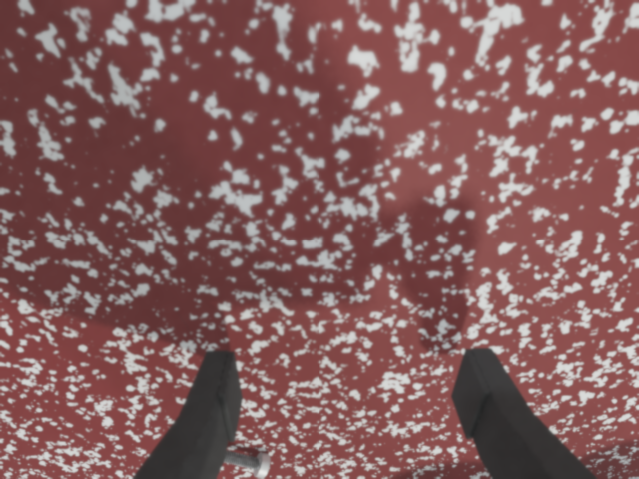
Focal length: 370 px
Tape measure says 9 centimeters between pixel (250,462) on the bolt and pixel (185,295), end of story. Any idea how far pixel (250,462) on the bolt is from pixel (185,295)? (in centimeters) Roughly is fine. 9 centimeters
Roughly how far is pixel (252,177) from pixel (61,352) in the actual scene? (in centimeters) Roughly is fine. approx. 9 centimeters
